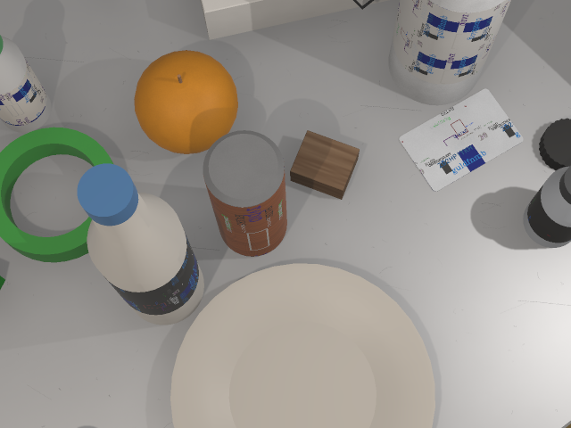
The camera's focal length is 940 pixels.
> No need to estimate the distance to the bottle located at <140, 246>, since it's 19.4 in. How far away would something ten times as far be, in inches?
194
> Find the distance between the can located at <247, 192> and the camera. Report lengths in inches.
21.1
